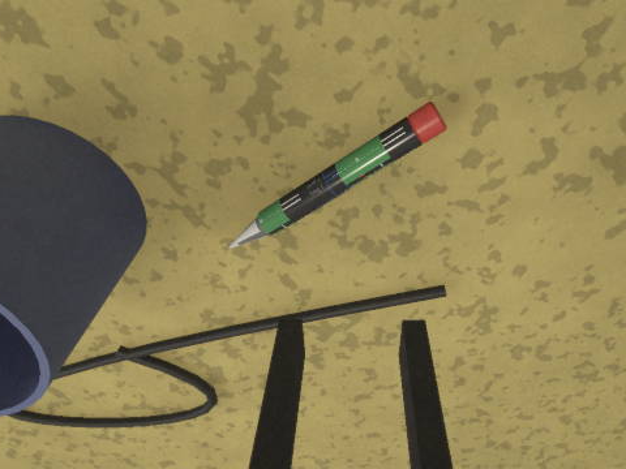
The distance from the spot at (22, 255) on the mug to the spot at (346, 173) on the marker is 0.115 metres.
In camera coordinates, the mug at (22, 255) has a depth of 0.14 metres.
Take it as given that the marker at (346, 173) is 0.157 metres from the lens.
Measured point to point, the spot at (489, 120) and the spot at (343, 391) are 0.188 metres apart.
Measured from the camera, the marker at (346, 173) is 0.157 metres away.
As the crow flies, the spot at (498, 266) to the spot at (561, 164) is 0.057 metres.
